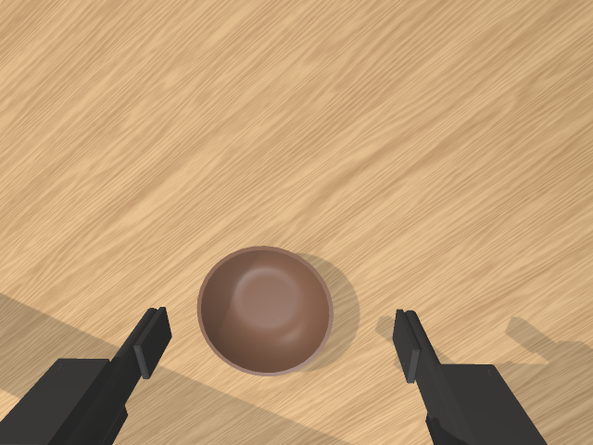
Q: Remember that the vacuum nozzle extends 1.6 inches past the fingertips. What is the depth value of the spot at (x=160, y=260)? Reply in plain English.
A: I'd estimate 9.7 inches.
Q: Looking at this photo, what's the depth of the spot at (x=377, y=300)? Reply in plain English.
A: 9.4 inches, roughly.
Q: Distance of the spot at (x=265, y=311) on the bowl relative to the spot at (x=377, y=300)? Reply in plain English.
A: Looks like 3.4 inches.
